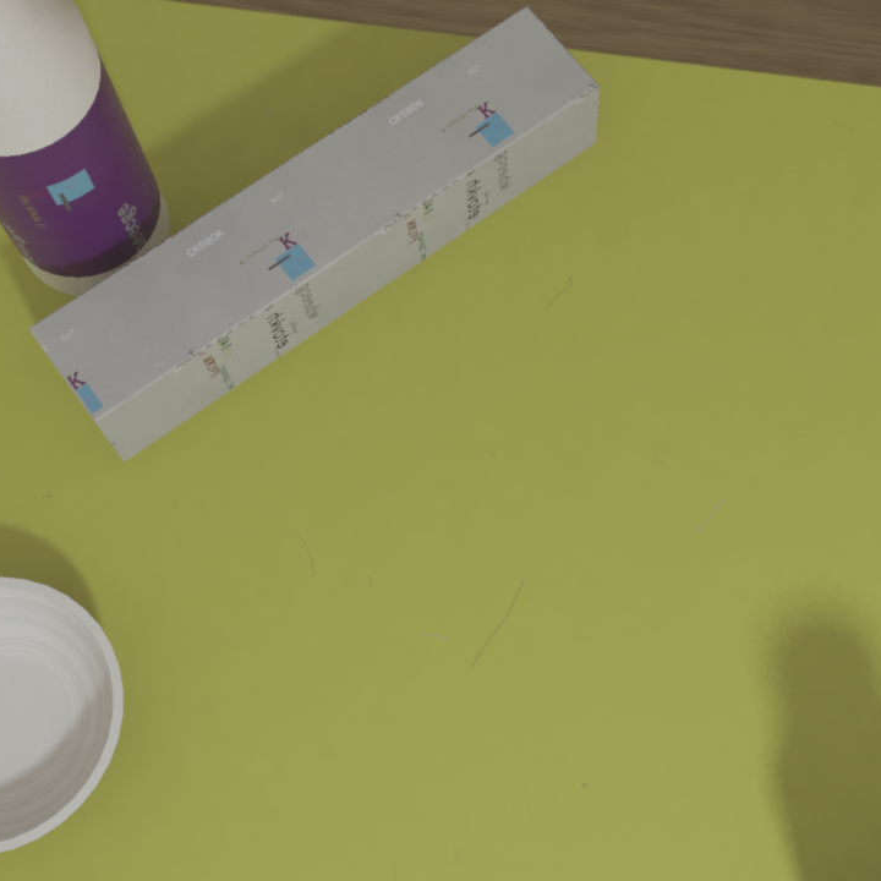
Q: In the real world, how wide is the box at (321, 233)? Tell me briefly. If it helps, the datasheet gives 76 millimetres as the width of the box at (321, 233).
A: 76 millimetres, as you mentioned.
